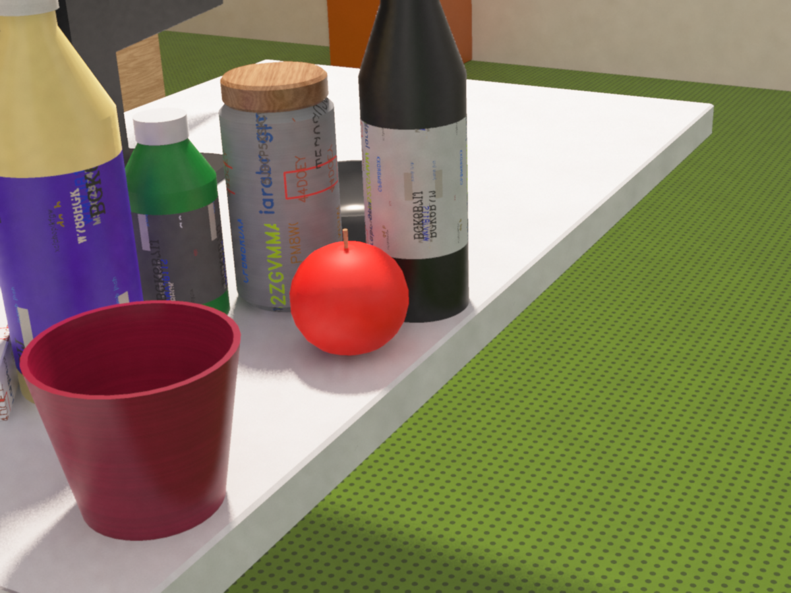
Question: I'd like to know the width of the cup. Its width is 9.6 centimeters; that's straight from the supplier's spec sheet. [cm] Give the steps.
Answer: True size: about 9.6 cm (your figure)
No estimate is needed, so the answer is 9.6 cm.
